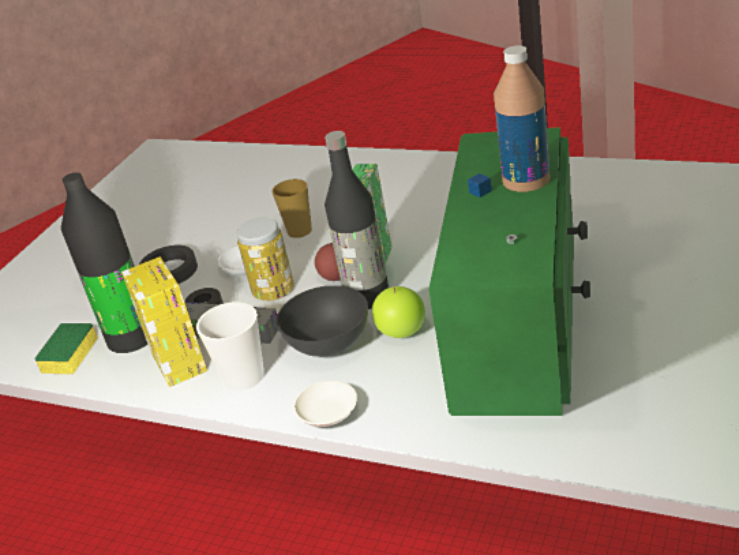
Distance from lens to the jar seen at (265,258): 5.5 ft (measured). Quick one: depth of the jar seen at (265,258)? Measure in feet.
5.5 ft

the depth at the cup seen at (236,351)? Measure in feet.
4.9 ft

